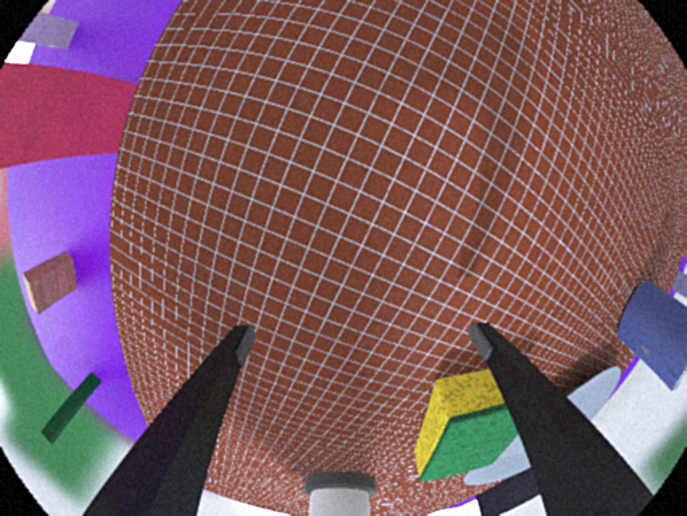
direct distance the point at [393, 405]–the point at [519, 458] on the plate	31 cm
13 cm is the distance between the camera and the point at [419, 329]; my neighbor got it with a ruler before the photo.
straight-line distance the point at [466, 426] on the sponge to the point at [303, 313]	12 cm
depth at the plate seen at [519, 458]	21 cm
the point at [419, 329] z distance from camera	13 cm
